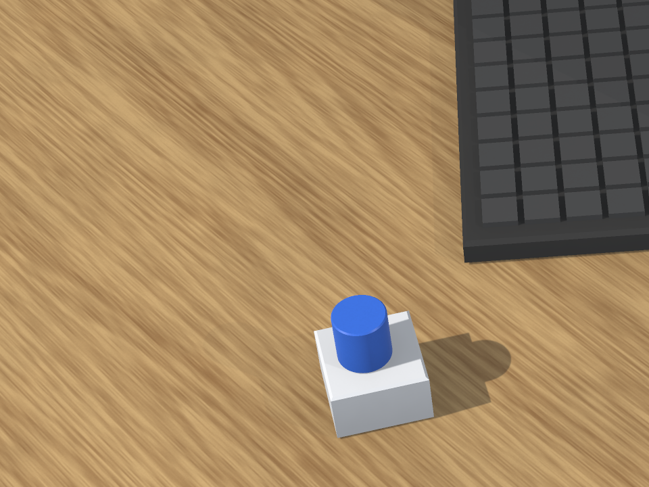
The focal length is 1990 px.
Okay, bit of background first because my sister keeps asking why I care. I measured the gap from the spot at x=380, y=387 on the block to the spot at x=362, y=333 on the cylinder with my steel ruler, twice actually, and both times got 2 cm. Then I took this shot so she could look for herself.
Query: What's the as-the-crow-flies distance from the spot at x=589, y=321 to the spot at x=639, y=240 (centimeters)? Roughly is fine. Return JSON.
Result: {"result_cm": 4}
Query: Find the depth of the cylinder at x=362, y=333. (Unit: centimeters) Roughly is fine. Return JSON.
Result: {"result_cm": 62}
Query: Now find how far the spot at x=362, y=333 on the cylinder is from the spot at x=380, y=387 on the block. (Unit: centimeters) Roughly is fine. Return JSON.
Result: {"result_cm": 2}
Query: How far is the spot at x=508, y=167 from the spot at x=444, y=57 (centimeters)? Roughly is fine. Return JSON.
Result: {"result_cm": 8}
